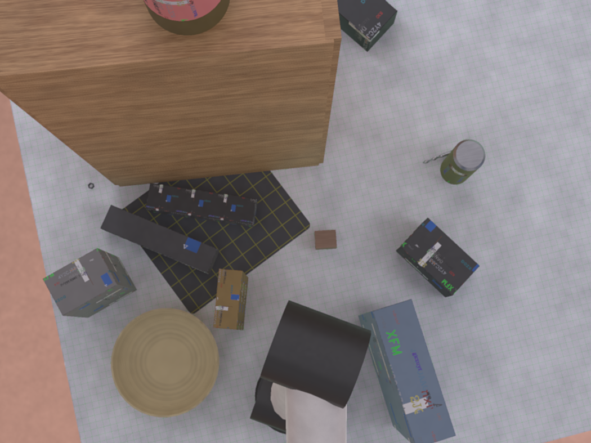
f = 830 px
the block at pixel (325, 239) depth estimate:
1.44 m
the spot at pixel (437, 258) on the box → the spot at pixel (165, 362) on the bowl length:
0.5 m
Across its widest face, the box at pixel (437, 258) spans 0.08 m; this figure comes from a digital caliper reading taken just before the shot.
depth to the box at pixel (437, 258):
1.42 m
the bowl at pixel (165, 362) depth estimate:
1.45 m
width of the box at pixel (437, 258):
0.08 m
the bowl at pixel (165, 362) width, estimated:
0.18 m
